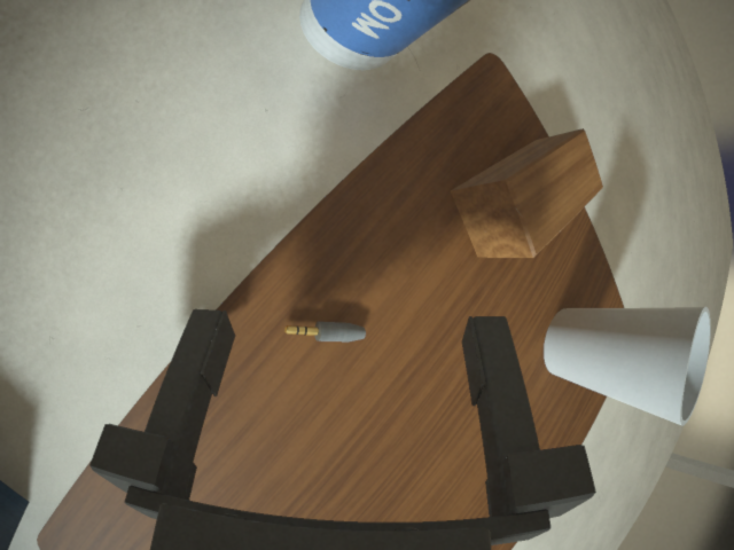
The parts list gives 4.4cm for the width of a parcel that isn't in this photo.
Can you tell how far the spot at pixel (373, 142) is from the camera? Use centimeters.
16.9
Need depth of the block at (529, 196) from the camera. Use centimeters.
16.1
